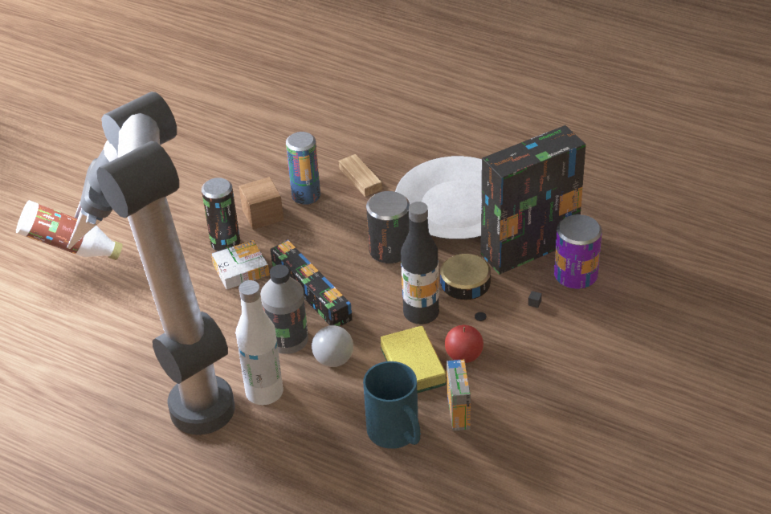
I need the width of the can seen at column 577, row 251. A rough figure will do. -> About 7 cm.
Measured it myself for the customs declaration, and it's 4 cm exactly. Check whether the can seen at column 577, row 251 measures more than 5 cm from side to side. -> no
